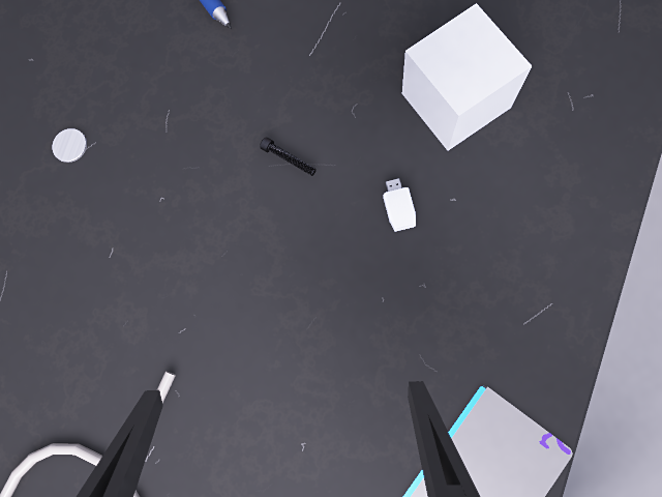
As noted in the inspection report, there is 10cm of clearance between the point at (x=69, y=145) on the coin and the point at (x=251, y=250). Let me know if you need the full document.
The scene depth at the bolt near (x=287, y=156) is 23.3cm.
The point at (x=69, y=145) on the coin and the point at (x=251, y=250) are 10cm apart.
